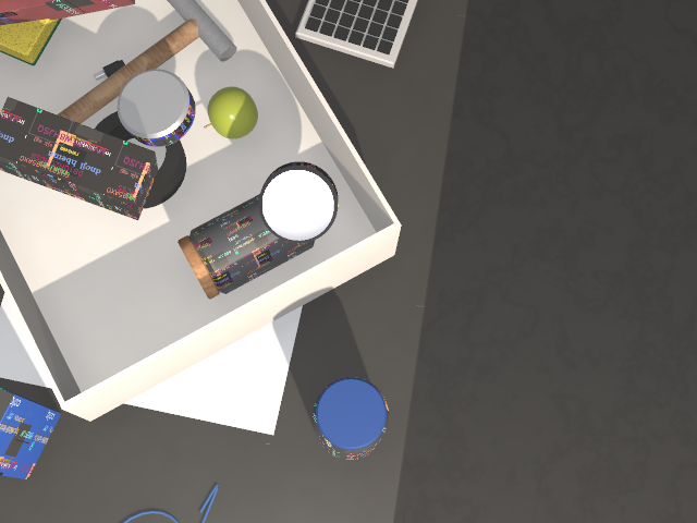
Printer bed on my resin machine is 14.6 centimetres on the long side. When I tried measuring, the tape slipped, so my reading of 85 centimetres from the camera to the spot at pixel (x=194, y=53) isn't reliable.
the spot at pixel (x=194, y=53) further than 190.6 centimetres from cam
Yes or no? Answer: No.
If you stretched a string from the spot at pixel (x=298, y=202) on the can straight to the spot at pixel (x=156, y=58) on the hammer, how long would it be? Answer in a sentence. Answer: The straight-line distance between the spot at pixel (x=298, y=202) on the can and the spot at pixel (x=156, y=58) on the hammer is 30.4 centimetres.
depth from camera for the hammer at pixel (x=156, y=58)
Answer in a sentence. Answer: Seen from the camera, the hammer at pixel (x=156, y=58) lies at a depth of 120.1 centimetres.
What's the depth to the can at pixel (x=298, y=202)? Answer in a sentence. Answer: The scene depth at the can at pixel (x=298, y=202) is 104.4 centimetres.
